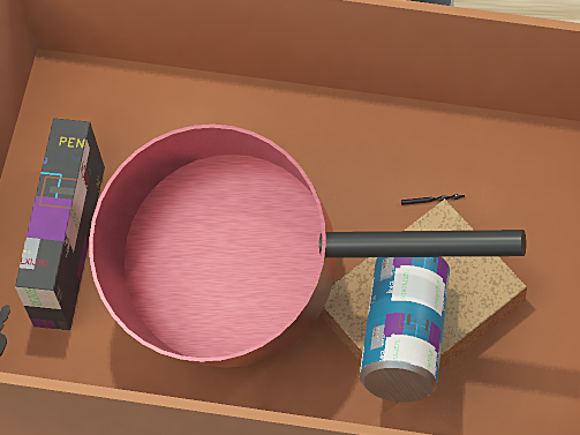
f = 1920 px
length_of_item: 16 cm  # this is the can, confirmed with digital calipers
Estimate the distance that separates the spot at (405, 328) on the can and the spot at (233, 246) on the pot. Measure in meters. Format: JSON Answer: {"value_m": 0.26}
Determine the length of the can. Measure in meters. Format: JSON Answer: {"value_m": 0.16}
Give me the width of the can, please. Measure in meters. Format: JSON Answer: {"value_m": 0.08}
